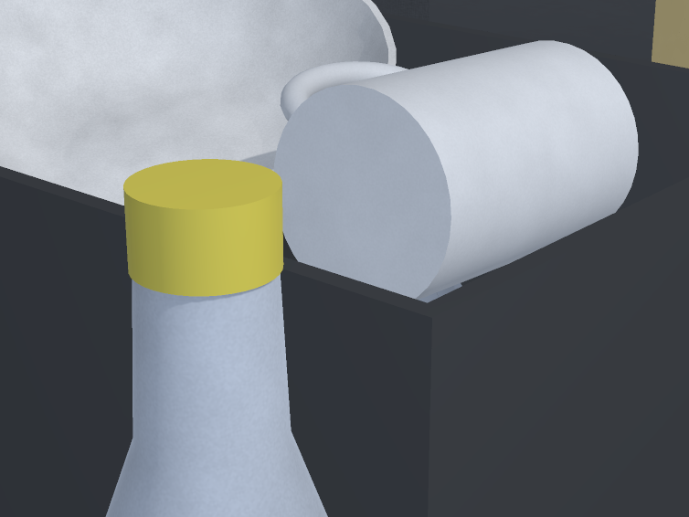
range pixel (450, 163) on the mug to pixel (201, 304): 20 centimetres.
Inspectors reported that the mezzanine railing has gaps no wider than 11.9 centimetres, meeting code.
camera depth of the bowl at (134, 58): 68 centimetres.
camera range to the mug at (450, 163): 47.9 centimetres.
